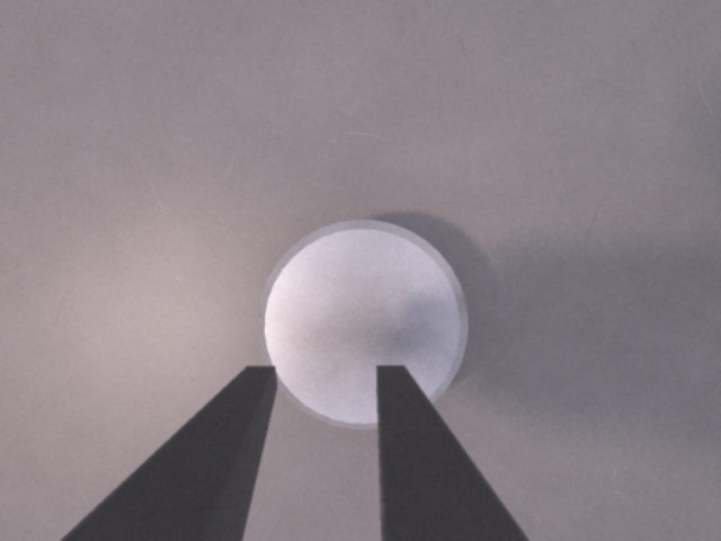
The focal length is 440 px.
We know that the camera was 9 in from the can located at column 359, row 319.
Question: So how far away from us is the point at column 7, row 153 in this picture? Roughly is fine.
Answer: Depth: 11 in.

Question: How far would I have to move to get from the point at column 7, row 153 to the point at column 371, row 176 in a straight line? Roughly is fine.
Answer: Straight line: 9 in.

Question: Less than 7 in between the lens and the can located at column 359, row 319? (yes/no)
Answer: No.

